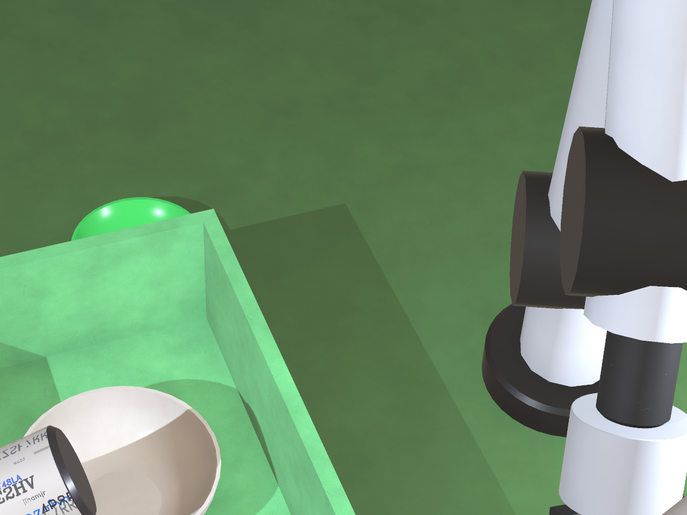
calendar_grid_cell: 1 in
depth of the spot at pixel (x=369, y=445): 50.8 in
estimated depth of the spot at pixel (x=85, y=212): 58 in
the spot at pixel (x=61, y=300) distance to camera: 51.2 in
